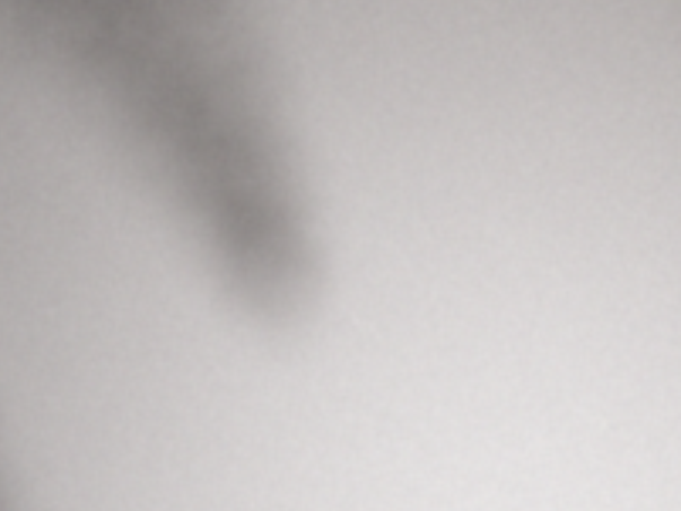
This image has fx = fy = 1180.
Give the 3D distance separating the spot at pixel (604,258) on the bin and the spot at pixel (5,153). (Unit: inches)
3.1
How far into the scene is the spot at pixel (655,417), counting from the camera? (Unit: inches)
6.8
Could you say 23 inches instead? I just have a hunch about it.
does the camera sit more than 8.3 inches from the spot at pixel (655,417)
No.
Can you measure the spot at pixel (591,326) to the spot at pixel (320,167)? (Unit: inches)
1.8
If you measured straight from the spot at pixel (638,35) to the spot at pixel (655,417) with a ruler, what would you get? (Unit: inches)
2.3
